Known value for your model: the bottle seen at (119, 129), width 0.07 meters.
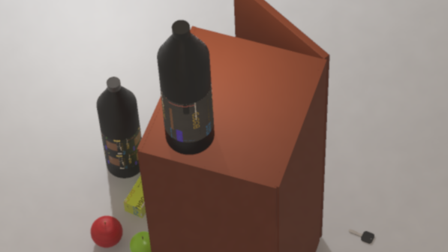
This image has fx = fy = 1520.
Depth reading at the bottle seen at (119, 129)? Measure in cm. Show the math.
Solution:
True span ≈ 7.0 cm (as stated)
Opposite edges: (101, 130), (139, 124)
Span in pixels = √((139 − 101)² + (130 − 124)²) = 38 px
Distance = focal length × true span / span in pixels = 1520 × 7.0 / 38 = 280.0 cm
